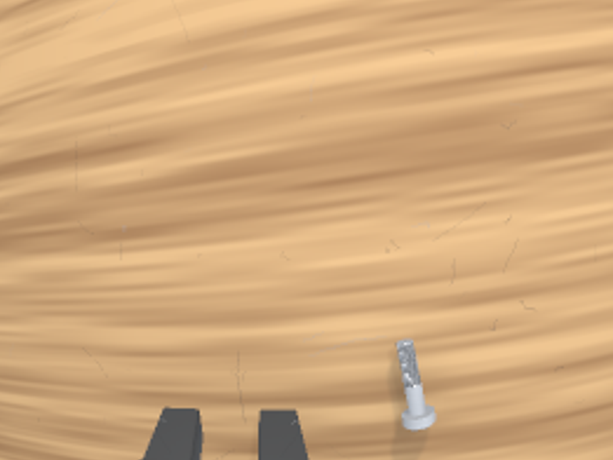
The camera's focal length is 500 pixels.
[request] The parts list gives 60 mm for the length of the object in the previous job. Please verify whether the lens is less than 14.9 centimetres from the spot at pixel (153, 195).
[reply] yes
